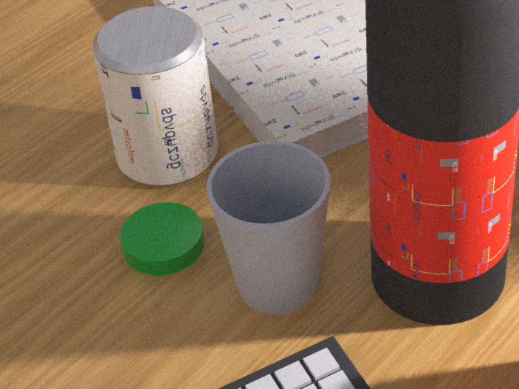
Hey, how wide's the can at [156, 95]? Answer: 7.2 centimeters
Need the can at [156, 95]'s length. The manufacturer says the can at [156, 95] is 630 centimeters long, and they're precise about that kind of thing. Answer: Roughly 12.6 centimeters. The 630 centimeters figure must have the wrong number or unit.
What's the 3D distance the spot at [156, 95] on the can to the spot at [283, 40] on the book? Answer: 16.7 centimeters
